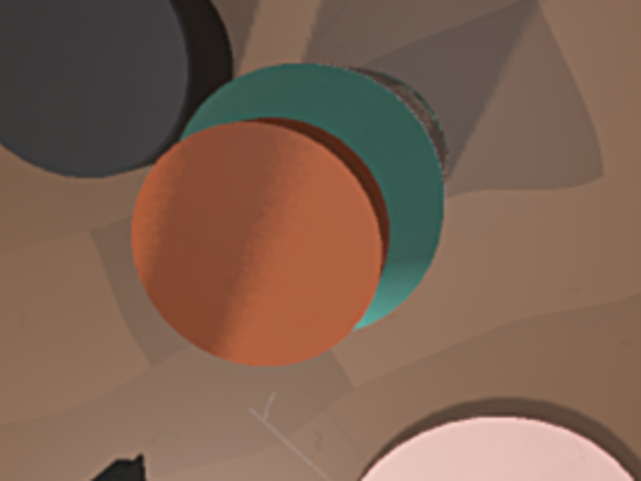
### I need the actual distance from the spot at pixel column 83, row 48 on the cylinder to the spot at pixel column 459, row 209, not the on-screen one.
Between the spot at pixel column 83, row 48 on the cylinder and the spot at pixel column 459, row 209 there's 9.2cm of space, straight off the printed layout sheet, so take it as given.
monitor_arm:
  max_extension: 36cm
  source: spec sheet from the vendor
No need to estimate: it's 9.2cm.

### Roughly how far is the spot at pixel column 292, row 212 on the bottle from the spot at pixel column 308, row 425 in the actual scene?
It comes to 13.8cm.

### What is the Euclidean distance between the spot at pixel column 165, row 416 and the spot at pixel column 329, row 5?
Straight line: 12cm.

